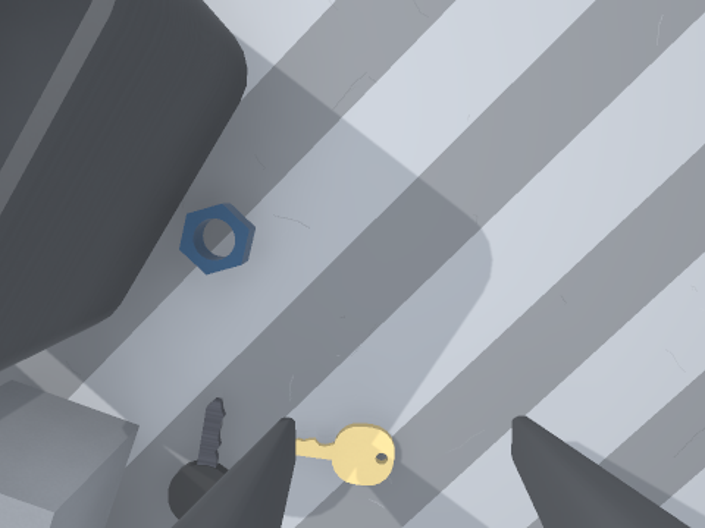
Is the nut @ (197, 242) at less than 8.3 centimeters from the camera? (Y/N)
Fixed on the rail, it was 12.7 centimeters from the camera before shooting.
N

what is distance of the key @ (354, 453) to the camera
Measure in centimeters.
The camera depth at the key @ (354, 453) is 13.5 centimeters.

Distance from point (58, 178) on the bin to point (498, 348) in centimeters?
Taking depth into account, point (58, 178) on the bin and point (498, 348) are 9.8 centimeters apart.

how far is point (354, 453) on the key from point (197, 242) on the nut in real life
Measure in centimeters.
Between point (197, 242) on the nut and point (354, 453) on the key, the distance is 6.2 centimeters.

